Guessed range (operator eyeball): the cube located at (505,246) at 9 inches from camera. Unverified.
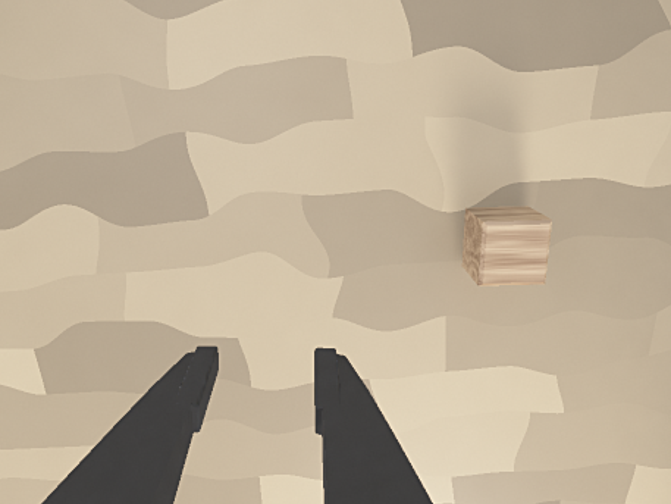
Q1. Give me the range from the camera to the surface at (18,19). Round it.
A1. About 7 inches

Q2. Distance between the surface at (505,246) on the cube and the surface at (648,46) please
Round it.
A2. About 4 inches

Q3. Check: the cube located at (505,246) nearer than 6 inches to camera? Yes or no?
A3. No

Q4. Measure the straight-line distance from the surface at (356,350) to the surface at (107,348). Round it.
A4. About 4 inches

